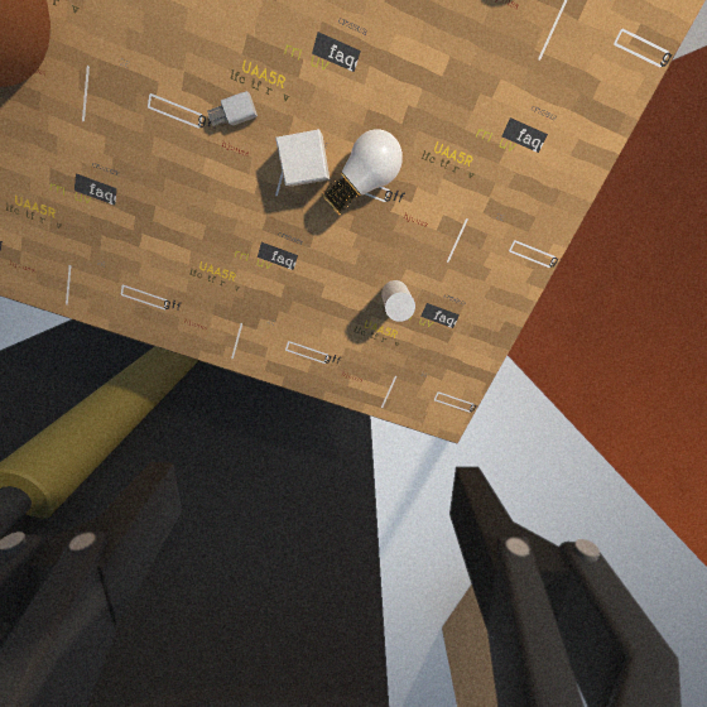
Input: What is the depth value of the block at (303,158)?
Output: 0.321 metres
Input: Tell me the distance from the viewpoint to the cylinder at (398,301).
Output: 0.348 metres
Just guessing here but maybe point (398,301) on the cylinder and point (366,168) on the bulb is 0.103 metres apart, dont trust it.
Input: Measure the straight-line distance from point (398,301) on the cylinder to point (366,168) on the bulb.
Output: 0.113 metres
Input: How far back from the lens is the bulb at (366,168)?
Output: 0.32 metres
